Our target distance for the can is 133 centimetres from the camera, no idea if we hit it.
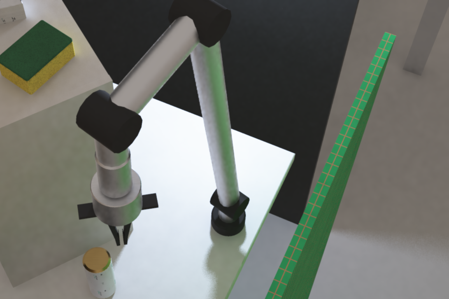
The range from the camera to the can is 144 centimetres.
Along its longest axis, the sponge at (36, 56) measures 11 centimetres.
